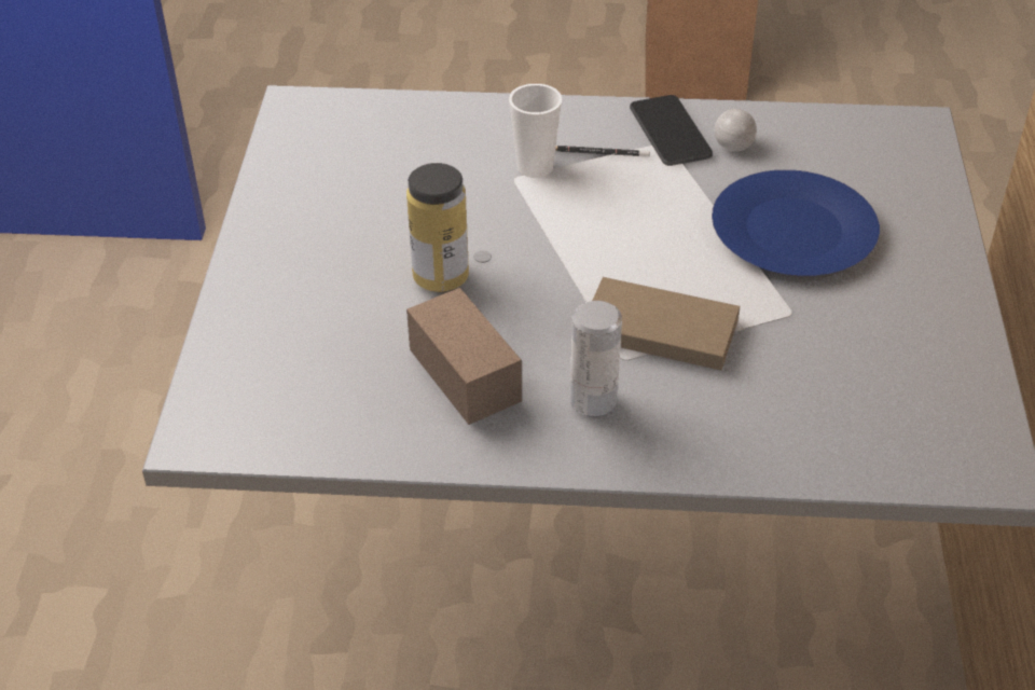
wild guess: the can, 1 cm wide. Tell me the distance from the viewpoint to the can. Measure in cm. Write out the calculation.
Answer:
Real size ≈ 5.1 cm
Edge pixels: (572, 358), (619, 359)
Apparent size = √((619 − 572)² + (359 − 358)²) = 47 px
Focal length ≈ 1480 px
Depth = focal length × real size ÷ apparent size = 1480 × 5.1 ÷ 47 = 160.6 cm
